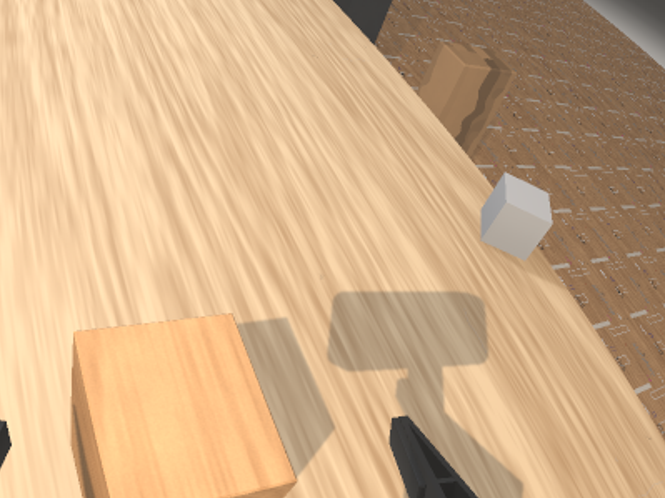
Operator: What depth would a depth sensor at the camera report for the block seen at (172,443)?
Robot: about 149mm
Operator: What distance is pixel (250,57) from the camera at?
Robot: about 455mm
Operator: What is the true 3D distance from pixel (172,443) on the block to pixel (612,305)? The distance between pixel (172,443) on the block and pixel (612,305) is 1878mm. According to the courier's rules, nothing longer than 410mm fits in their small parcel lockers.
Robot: 1878mm
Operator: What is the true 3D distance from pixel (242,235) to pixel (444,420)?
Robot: about 137mm
